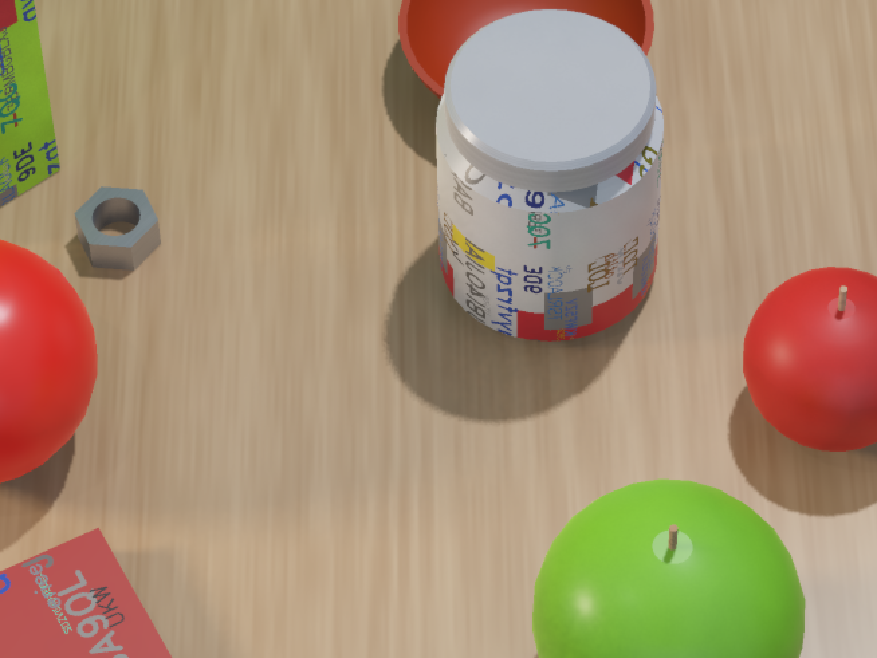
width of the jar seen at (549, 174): 7 cm
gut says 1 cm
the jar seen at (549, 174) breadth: 7 cm
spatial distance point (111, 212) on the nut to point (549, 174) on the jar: 18 cm
